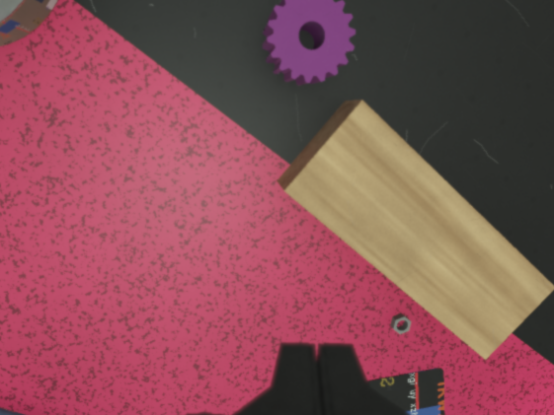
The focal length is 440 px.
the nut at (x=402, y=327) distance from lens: 9.8 inches
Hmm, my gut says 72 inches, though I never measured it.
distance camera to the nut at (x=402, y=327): 9.8 inches
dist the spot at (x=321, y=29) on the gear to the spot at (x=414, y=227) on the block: 3.9 inches
